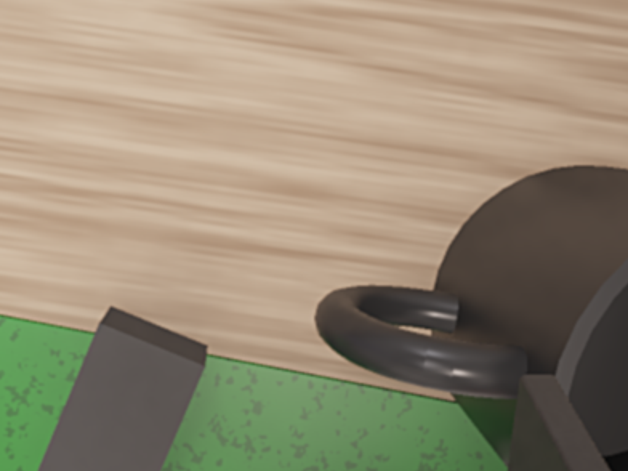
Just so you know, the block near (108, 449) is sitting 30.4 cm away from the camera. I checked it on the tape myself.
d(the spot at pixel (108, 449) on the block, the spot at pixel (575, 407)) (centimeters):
17
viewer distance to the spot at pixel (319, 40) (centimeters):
32.5
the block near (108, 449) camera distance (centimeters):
30.4
